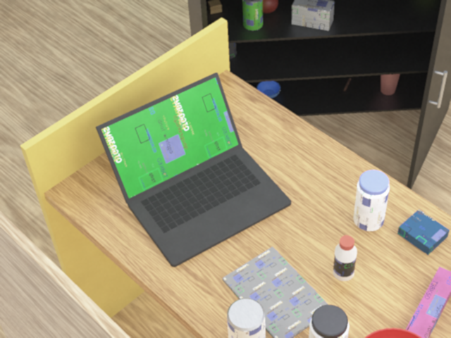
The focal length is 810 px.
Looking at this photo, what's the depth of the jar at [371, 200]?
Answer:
I'd estimate 1.74 metres.
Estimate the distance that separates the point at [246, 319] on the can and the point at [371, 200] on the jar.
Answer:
I'd say 0.39 metres.
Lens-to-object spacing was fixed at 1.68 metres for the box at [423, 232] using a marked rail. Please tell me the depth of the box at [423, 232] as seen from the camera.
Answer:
Depth: 1.68 metres.
